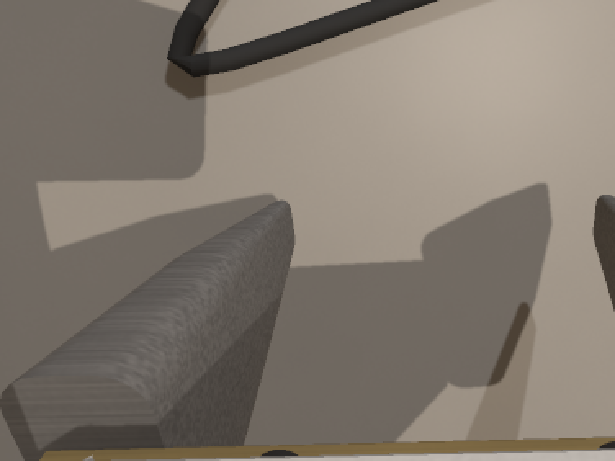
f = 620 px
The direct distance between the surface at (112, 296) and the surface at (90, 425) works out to 8 cm.
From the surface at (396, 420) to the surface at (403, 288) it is 3 cm.
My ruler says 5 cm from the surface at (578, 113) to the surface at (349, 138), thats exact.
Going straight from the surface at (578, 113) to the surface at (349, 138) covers 5 cm.
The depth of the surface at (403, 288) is 14 cm.
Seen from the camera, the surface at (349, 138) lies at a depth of 13 cm.
